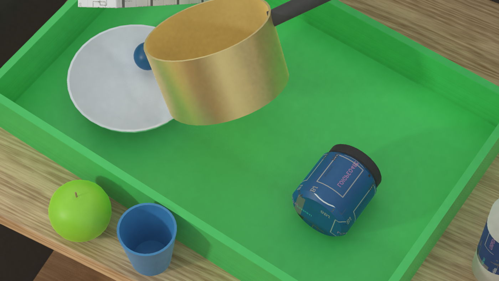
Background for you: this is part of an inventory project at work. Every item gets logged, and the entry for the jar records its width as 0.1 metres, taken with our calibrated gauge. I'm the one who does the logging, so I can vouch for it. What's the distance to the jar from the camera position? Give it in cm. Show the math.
Real span = 10.0 cm (given)
Opposite edges: (311, 170), (363, 209)
Span in the image = √((363 − 311)² + (209 − 170)²) = 65 px
Focal length ≈ 1200 px
Depth = focal length × real span / span in the image = 1200 × 10.0 / 65 = 184.6 cm
